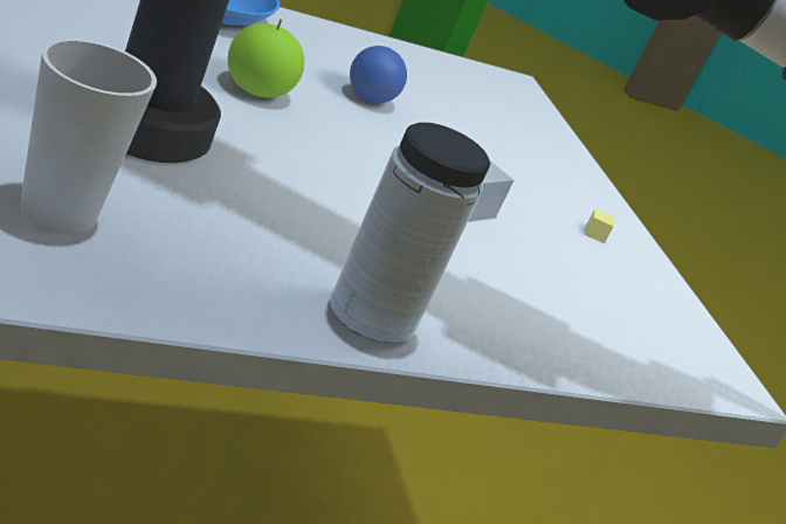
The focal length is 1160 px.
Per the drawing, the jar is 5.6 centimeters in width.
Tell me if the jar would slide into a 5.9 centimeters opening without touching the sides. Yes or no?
yes
